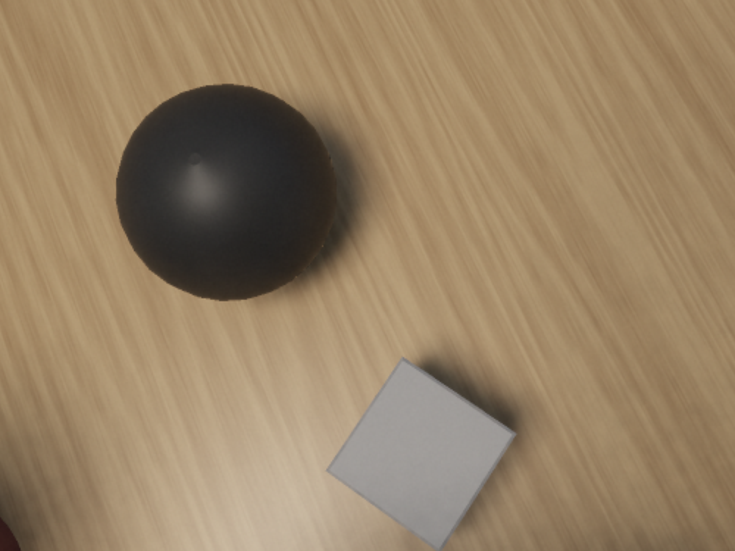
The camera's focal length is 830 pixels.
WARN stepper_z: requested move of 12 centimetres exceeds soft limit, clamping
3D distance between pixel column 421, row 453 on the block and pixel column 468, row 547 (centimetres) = 4.9
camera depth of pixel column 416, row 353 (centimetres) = 26.6
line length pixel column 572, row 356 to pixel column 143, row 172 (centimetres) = 14
